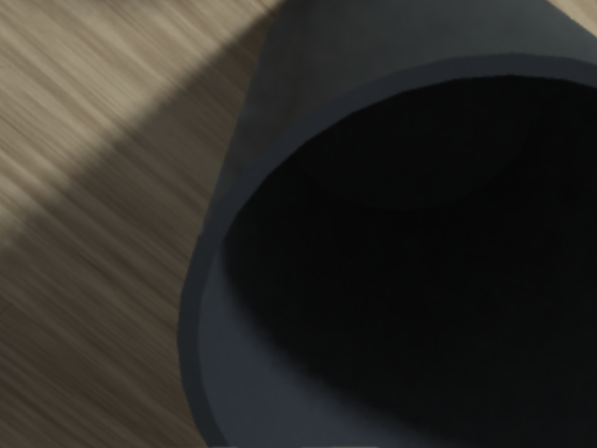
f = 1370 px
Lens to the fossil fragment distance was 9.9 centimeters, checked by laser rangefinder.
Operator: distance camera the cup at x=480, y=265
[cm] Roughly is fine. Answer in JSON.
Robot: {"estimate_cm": 27}
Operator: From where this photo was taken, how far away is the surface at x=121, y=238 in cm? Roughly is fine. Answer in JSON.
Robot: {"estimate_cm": 30}
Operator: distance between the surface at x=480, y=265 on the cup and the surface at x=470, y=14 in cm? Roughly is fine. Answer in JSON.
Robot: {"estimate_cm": 8}
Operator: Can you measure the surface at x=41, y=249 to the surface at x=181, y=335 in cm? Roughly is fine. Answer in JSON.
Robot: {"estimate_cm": 11}
